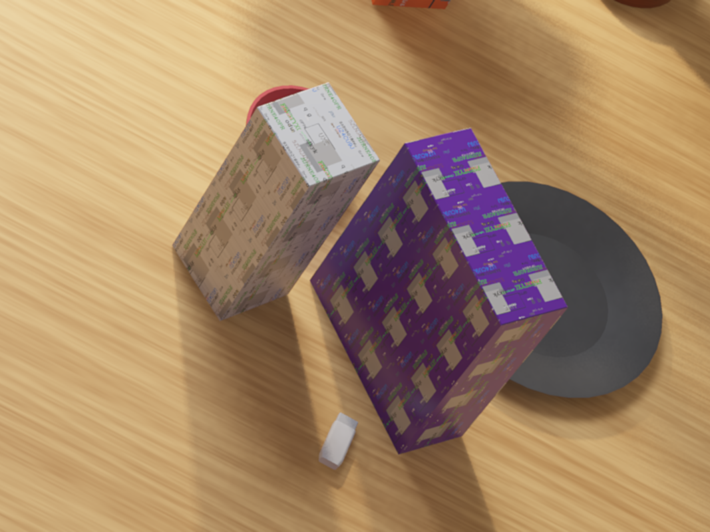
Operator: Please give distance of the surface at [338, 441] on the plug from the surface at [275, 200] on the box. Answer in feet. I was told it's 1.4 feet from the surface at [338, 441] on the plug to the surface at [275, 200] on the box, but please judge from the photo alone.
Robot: 0.7
